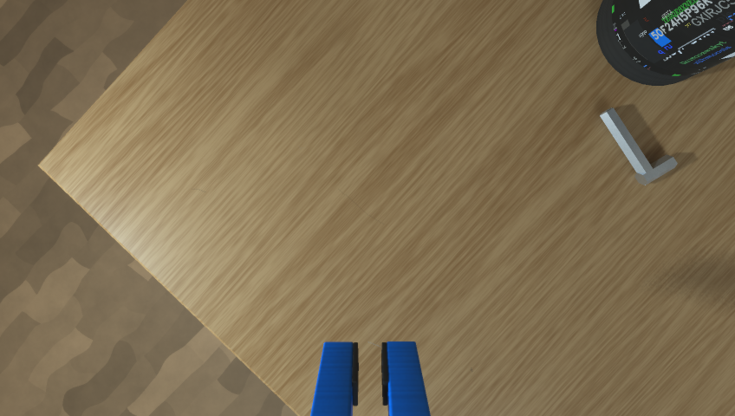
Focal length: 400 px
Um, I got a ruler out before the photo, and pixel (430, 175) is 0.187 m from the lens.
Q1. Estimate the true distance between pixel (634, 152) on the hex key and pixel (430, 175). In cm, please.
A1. 9

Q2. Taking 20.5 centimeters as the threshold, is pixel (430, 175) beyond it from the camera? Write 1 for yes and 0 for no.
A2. 0

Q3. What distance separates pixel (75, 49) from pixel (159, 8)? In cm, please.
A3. 18

